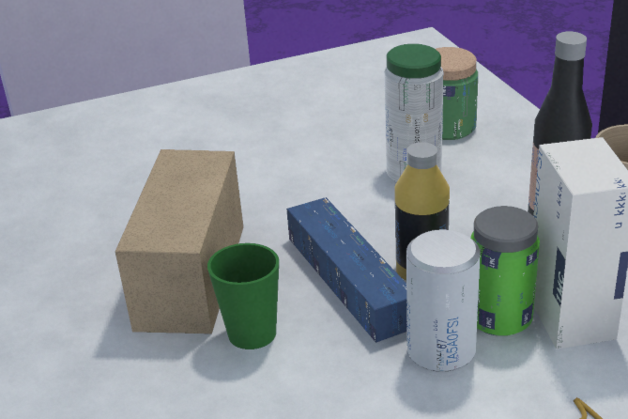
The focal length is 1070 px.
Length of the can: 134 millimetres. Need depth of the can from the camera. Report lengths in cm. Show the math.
Real size = 13.4 cm, as given
Endpoints: (443, 230), (443, 371)
Apparent size = 371 - 230 = 141 px
Depth = focal length · real size / apparent size = 1070 · 13.4 / 141 = 101.7 cm
